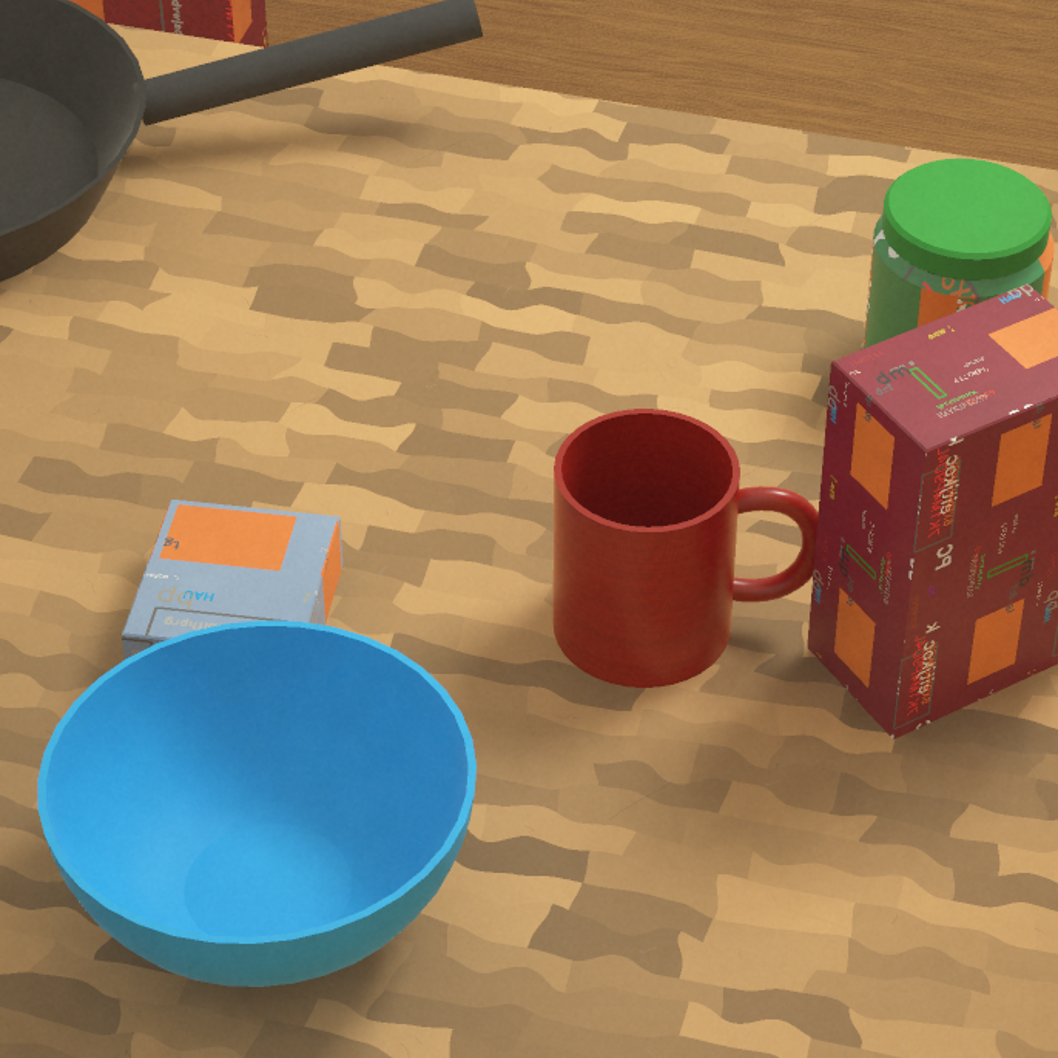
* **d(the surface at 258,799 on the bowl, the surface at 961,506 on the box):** 29.6 centimetres
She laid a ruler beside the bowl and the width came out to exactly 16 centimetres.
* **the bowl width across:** 16 centimetres
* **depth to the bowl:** 118.4 centimetres
